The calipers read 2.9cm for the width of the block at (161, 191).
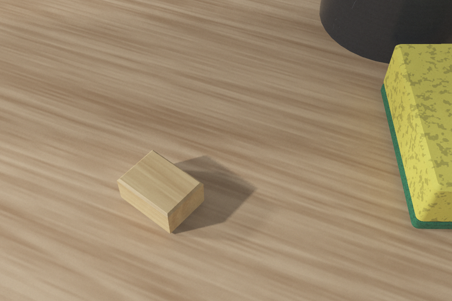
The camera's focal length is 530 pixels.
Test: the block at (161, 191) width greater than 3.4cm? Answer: No
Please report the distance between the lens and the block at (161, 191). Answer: That's 20.1cm.
